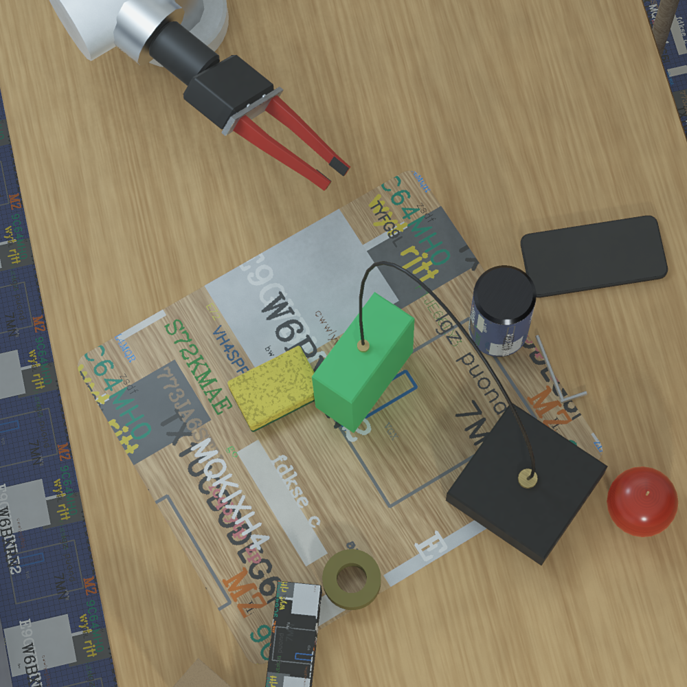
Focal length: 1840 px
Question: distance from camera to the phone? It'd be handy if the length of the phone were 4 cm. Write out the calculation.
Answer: Actual span ≈ 15.6 cm
Edge pixels: (525, 267), (662, 245)
Span in pixels = √((662 − 525)² + (267 − 245)²) = 139 px
Depth = focal length × actual span ÷ span in pixels = 1840 × 15.6 ÷ 139 = 206.5 cm
